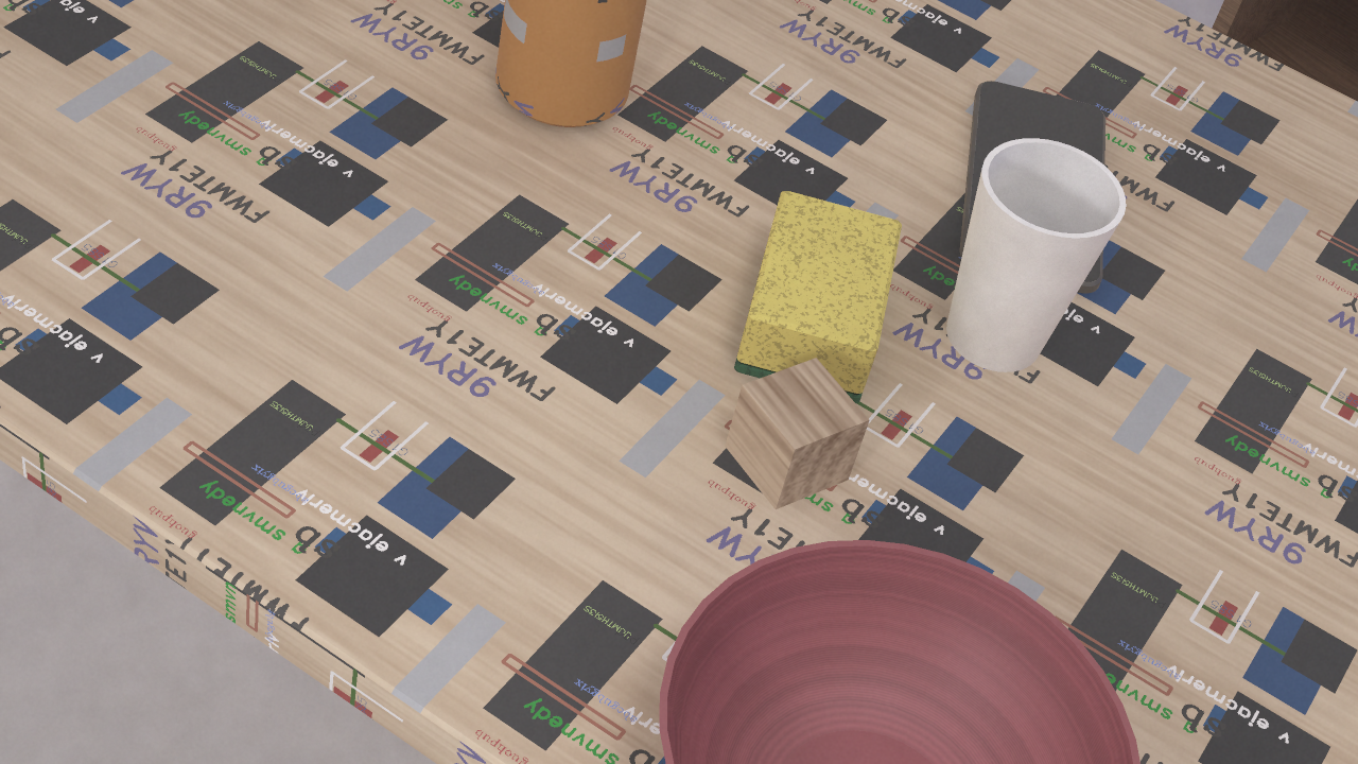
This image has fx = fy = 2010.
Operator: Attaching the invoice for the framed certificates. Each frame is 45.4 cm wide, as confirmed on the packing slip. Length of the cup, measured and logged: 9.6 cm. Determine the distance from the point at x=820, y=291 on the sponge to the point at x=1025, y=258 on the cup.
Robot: It comes to 8.2 cm.
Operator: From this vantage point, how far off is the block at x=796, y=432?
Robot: That's 74.7 cm.
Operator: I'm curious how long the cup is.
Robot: No need to estimate: it's 9.6 cm.
